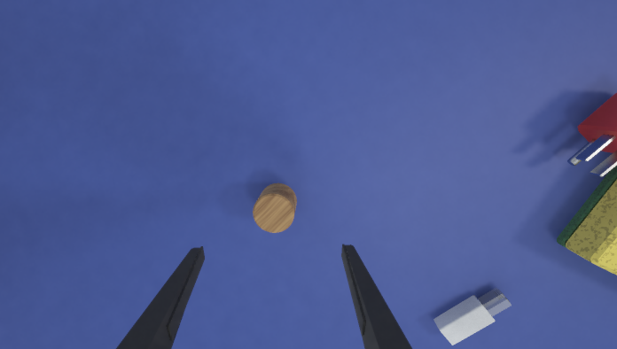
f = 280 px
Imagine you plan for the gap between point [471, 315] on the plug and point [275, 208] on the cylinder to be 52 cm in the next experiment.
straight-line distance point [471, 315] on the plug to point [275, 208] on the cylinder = 15 cm
